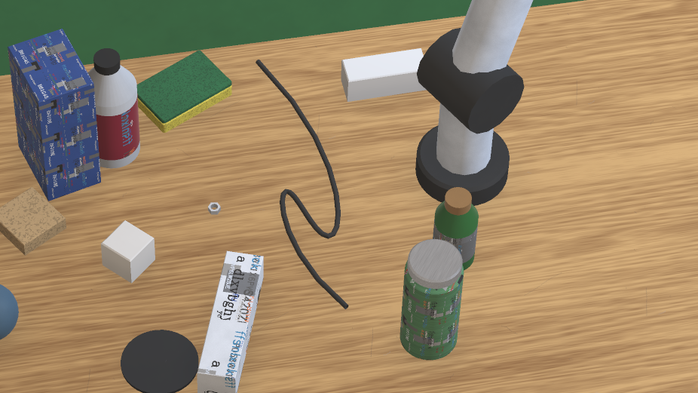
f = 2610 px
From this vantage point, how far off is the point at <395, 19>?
11.8 ft
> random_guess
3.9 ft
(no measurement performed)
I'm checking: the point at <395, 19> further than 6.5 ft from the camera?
yes
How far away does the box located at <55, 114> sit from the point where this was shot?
9.6 ft
